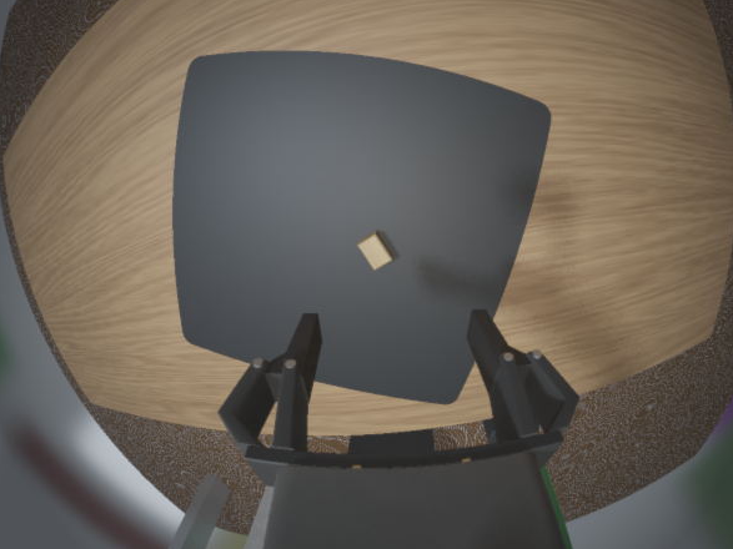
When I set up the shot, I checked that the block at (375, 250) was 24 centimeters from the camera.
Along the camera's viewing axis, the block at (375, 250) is 24 centimeters out.
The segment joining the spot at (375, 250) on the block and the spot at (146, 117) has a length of 29.2 centimeters.
